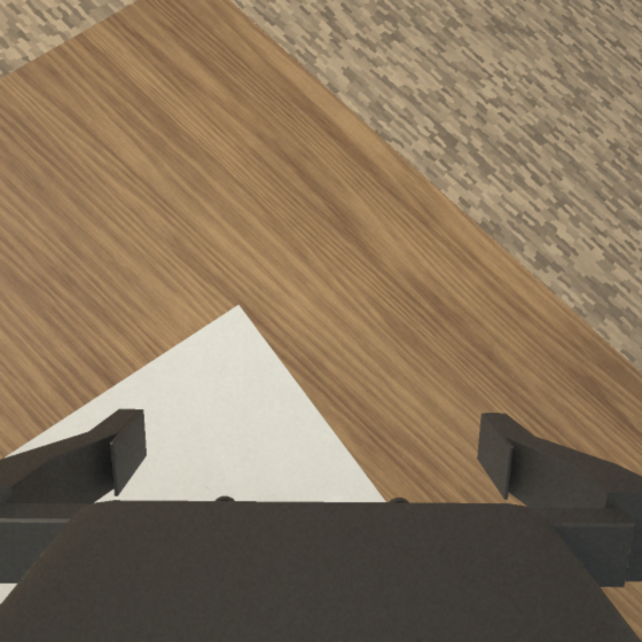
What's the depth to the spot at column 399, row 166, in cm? ~27.7 cm
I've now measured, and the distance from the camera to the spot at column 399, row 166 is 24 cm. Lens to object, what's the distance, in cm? 24 cm
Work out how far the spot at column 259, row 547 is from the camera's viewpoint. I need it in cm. ~6.7 cm
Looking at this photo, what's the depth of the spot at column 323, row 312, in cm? ~21.1 cm
